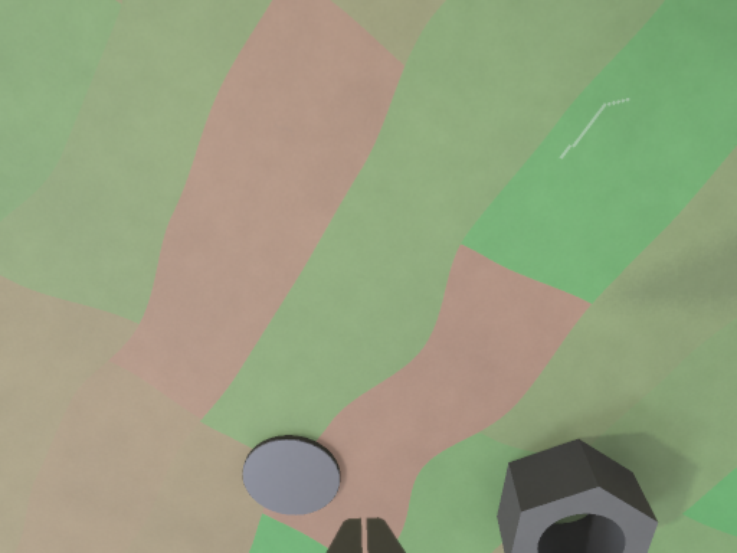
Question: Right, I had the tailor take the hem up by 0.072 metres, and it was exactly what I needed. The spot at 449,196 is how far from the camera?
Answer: 0.133 metres

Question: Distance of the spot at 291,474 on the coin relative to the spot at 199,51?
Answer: 0.104 metres

